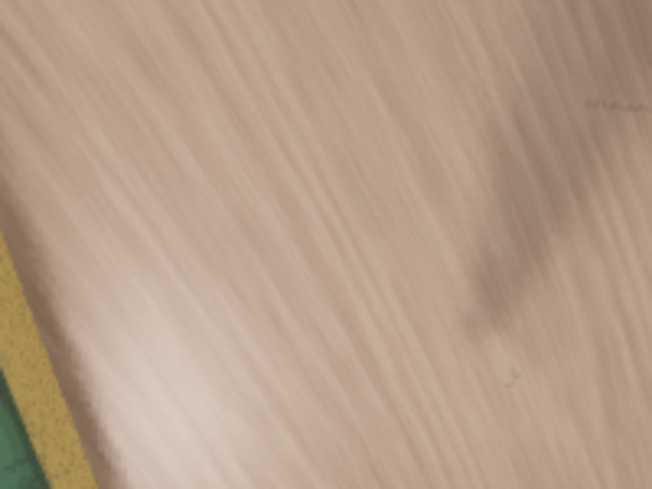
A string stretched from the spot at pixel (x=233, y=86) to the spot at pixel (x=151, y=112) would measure 10 mm.
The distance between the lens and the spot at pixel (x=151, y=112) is 113 mm.
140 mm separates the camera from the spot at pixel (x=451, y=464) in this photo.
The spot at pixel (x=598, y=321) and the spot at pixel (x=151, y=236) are 65 mm apart.
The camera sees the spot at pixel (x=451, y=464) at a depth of 140 mm.
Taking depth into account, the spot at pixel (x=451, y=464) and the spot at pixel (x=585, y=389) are 23 mm apart.
